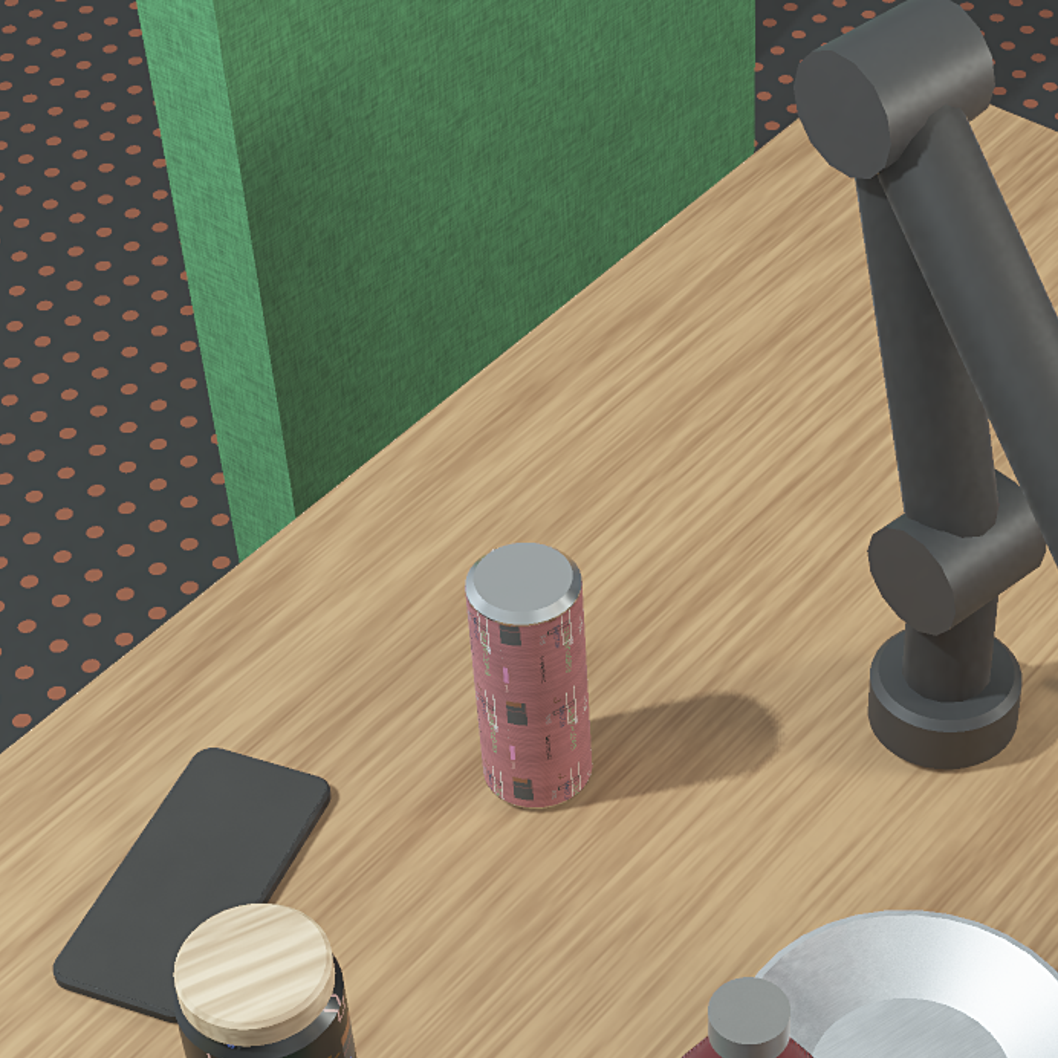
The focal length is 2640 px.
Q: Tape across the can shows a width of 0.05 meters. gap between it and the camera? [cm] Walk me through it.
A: True span ≈ 5.0 cm (as stated)
Edge pixels: (475, 679), (586, 672)
Apparent span = √((586 - 475)² + (679 - 672)²) = 111 px
Distance = focal length × true span / apparent span = 2640 × 5.0 / 111 = 118.9 cm
